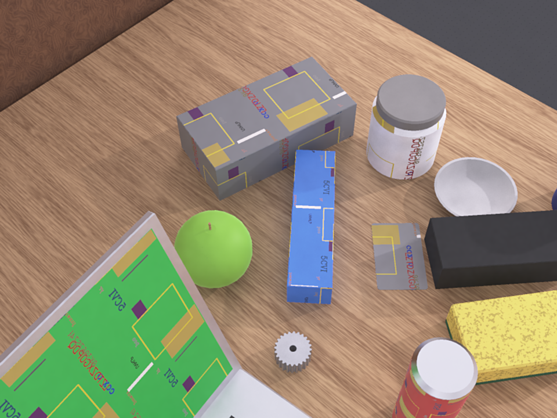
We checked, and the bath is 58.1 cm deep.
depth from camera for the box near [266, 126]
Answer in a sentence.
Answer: The depth of the box near [266, 126] is 81.5 cm.
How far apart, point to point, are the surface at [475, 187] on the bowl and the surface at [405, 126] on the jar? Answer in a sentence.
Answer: As the crow flies, the surface at [475, 187] on the bowl to the surface at [405, 126] on the jar is 12.9 cm.
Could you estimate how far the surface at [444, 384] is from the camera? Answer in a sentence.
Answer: The surface at [444, 384] sits 55.3 cm from the camera.
